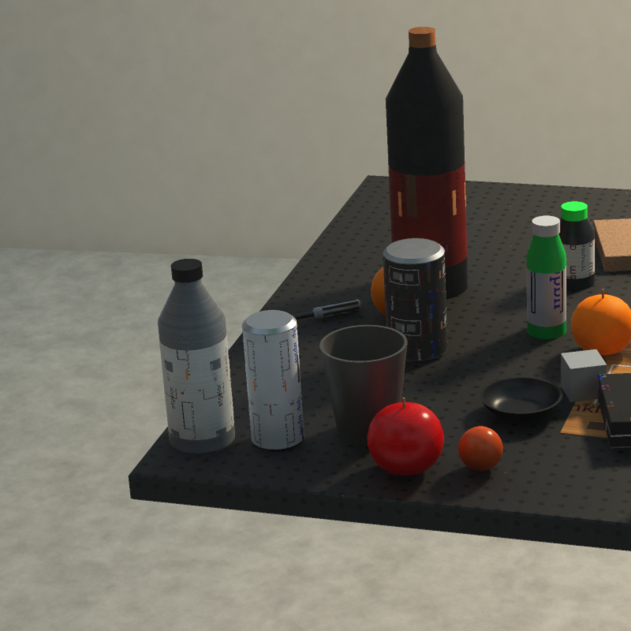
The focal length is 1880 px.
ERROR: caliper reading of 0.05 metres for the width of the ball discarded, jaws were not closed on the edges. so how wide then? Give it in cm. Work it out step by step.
Depth ≈ 178.8 cm
Opposite edges: (458, 448), (502, 448)
Span in the image = 502 − 458 = 44 px
Physical span = depth × span in the image ÷ focal length = 178.8 × 44 ÷ 1880 = 4.2 cm
